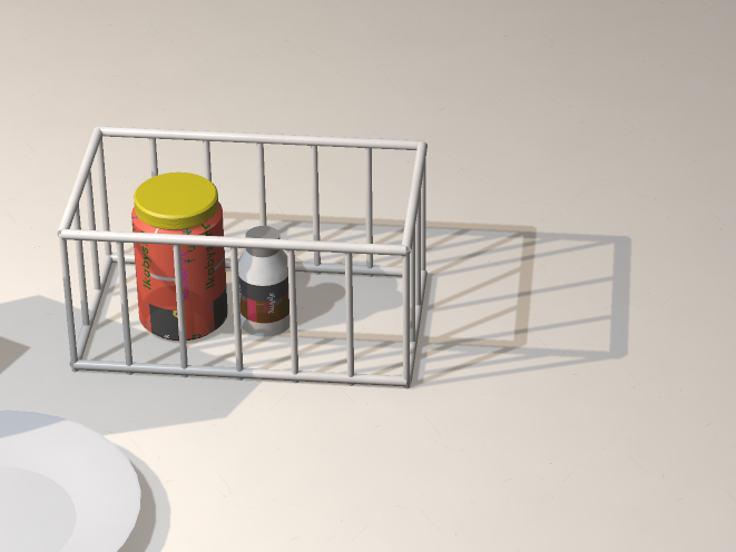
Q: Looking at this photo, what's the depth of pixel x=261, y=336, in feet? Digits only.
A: 7.6
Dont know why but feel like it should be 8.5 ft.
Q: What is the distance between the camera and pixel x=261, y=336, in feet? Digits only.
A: 7.6
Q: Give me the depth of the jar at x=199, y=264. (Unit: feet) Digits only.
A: 7.5
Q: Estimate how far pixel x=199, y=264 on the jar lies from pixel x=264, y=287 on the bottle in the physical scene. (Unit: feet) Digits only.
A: 0.2
